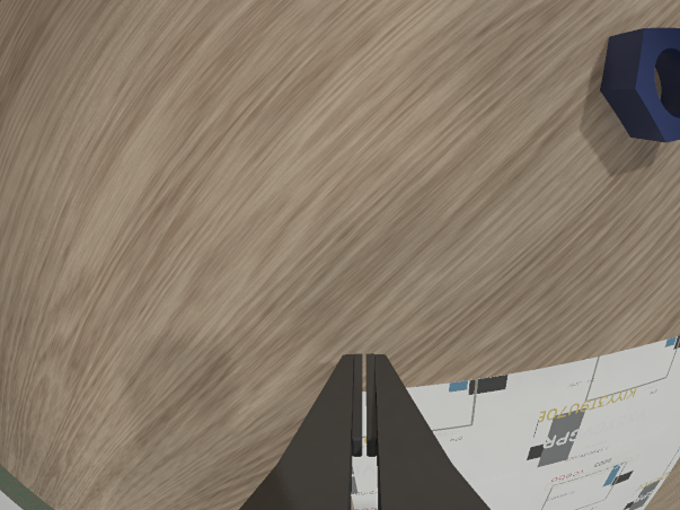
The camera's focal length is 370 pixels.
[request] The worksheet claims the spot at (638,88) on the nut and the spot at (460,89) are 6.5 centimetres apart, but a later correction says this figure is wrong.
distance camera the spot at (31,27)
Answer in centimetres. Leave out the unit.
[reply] 7.9
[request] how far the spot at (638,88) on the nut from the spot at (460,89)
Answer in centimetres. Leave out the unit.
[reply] 4.9
